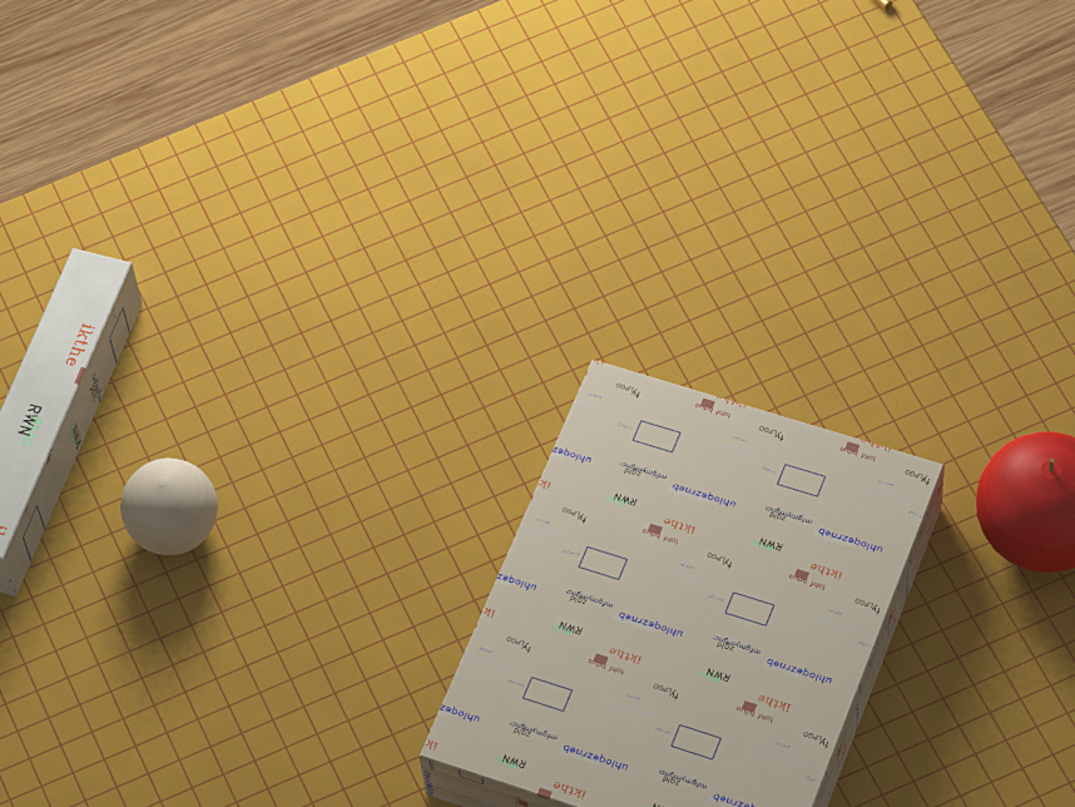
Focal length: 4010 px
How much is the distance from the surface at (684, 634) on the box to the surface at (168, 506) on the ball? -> About 0.3 m apart.
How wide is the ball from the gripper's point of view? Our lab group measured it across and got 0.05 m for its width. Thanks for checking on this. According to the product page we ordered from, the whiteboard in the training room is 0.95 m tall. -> It's 0.05 m.
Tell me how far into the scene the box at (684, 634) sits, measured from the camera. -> That's 2.01 m.
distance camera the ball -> 2.07 m from the camera.
